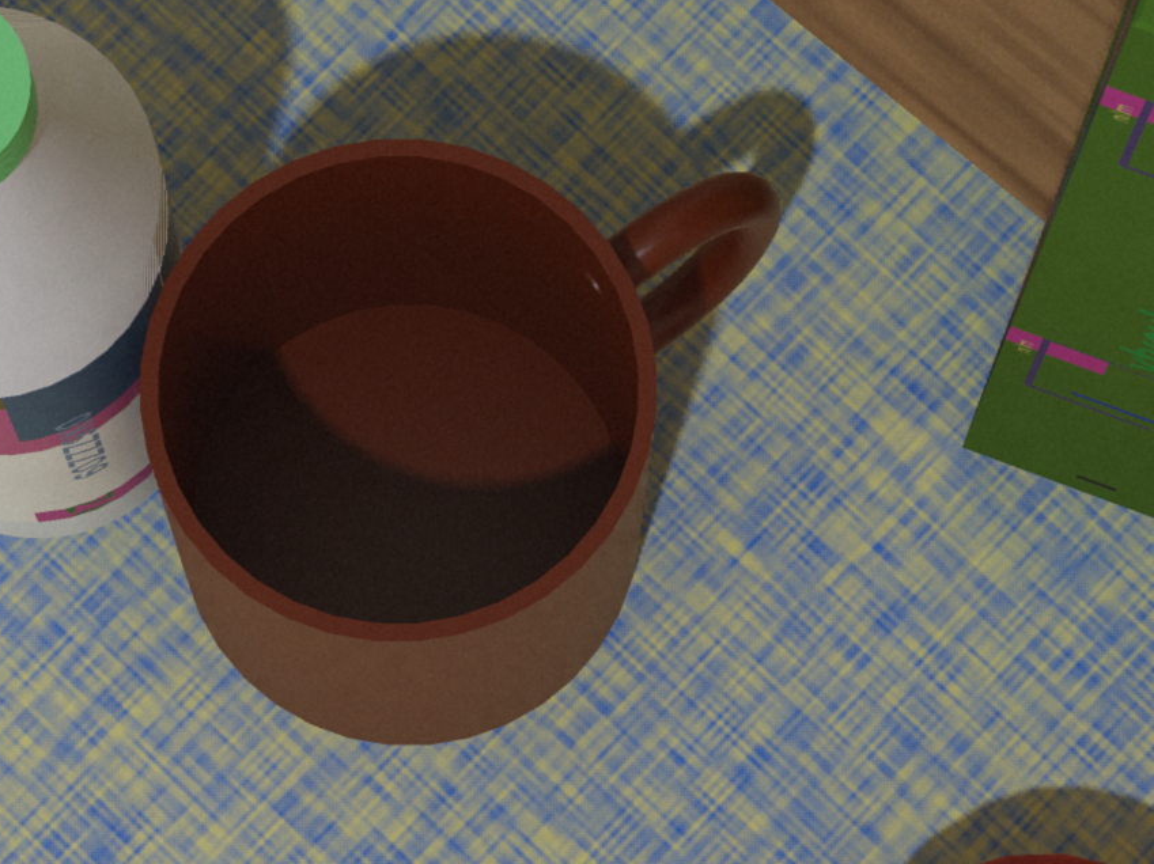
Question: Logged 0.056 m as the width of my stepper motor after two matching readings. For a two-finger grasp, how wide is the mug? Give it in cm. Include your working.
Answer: Distance ≈ 84.0 cm
Opposite edges: (159, 295), (644, 494)
Size in pixels = √((644 - 159)² + (494 - 295)²) = 524 px
Focal length ≈ 5090 px
Actual size = distance × size in pixels / focal length = 84.0 × 524 / 5090 = 8.6 cm
